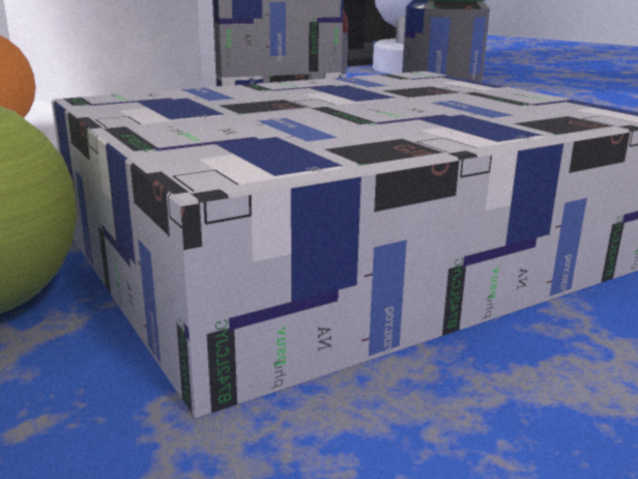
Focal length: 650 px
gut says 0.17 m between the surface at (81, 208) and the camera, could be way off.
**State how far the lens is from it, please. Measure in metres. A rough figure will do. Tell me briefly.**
Roughly 0.26 m from the viewpoint.

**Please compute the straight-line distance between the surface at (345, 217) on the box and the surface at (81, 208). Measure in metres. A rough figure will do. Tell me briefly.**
My estimate is 0.13 m.

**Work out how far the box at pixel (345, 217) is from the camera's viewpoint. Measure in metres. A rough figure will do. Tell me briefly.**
0.18 m, roughly.

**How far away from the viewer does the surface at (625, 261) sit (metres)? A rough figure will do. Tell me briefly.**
I'd say 0.26 m.

